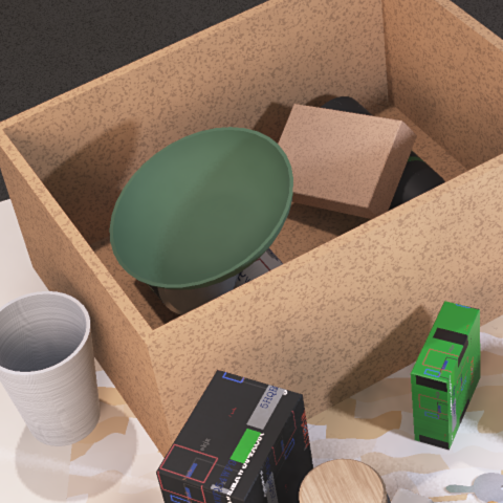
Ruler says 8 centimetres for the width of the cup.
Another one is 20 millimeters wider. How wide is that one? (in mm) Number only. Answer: 100
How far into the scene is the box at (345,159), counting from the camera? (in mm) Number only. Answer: 1251
